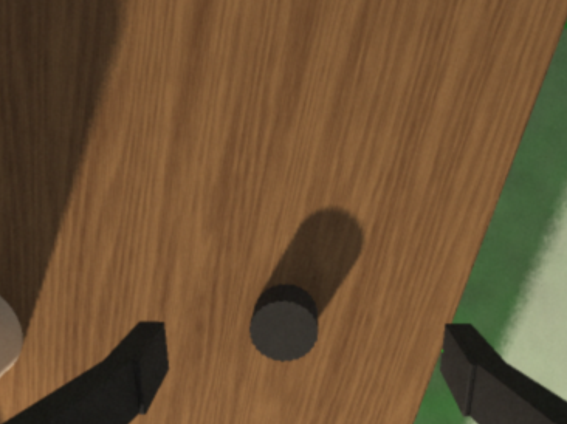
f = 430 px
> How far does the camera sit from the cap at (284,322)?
23.4 cm.
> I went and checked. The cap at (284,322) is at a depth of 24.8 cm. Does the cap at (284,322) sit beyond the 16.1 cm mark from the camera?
Yes
